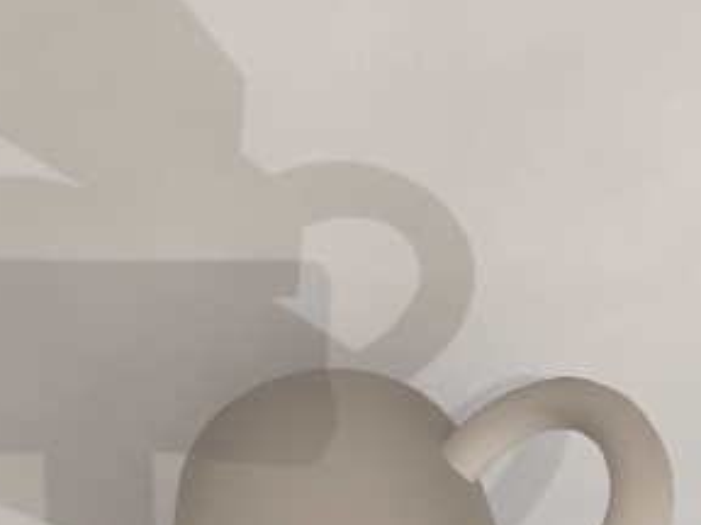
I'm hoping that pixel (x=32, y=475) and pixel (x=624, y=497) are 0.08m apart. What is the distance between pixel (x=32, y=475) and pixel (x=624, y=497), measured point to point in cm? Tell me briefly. Between pixel (x=32, y=475) and pixel (x=624, y=497), the distance is 13.2 cm.
